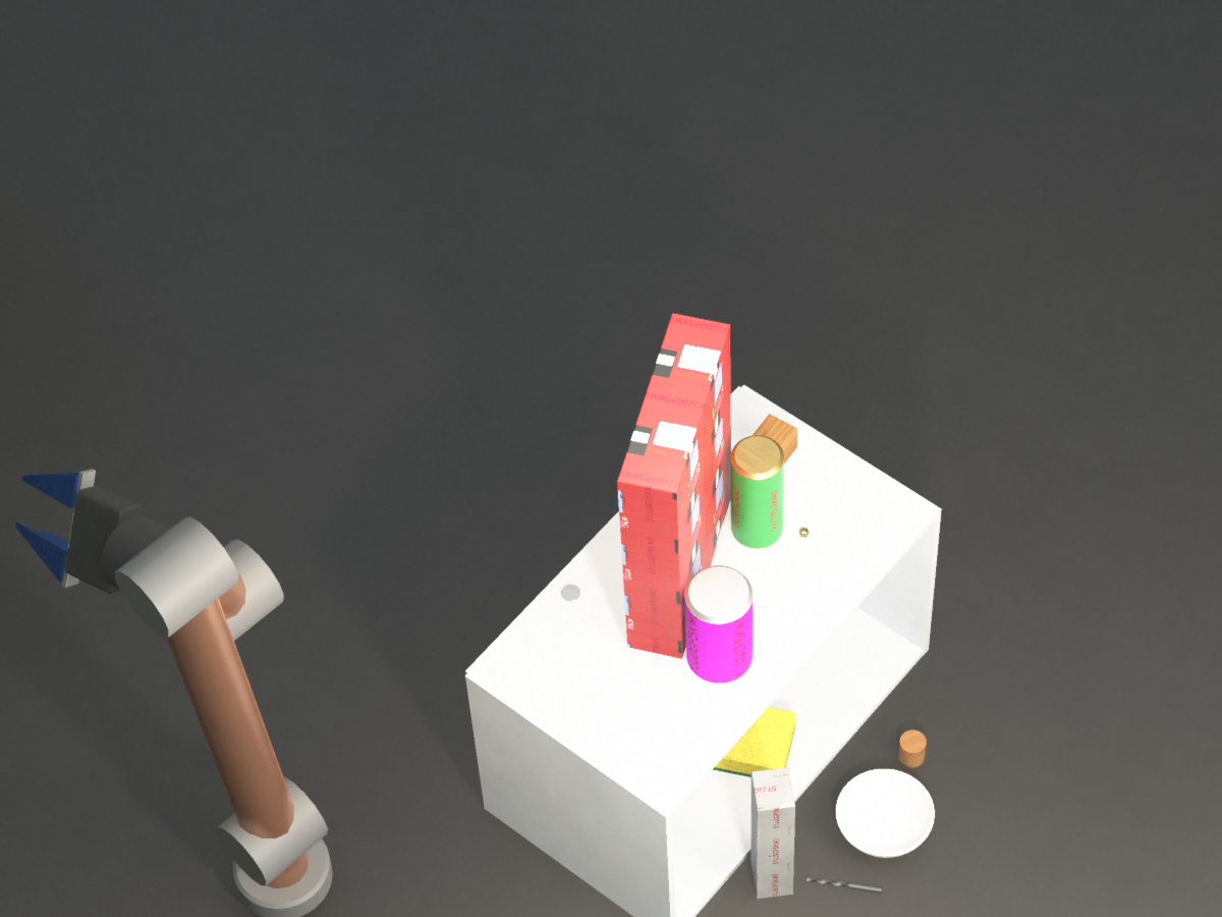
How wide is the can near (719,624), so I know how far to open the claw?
0.06 m
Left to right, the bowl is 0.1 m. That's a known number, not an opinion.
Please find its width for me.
0.1 m
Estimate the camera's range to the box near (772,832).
3.24 m
